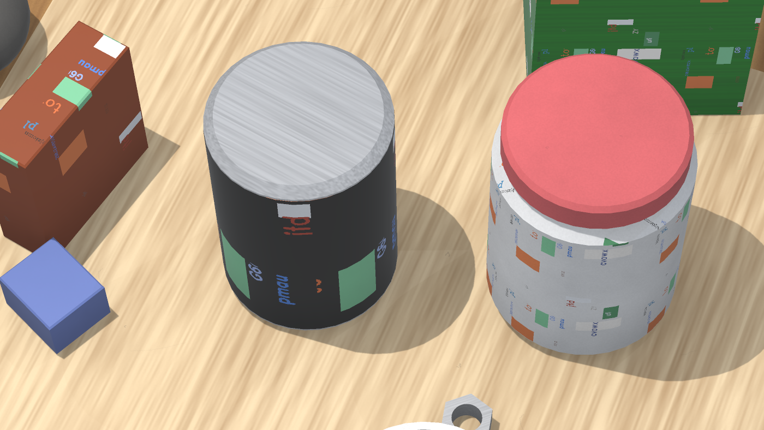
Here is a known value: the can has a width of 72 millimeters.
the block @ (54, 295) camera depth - 910 millimeters.
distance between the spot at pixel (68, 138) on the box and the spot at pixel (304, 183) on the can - 121 millimeters.
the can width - 72 millimeters.
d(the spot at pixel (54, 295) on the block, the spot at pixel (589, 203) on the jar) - 231 millimeters.
